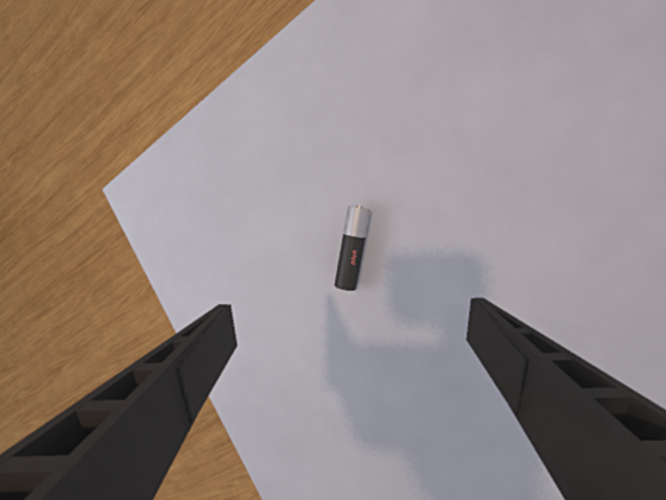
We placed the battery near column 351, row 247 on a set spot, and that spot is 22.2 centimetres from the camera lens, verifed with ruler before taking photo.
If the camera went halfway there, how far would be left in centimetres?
11.1 centimetres.
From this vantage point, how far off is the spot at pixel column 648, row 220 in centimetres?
17.7 centimetres.
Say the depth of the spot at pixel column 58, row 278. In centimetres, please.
145.4 centimetres.
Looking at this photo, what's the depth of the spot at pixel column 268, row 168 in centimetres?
25.9 centimetres.
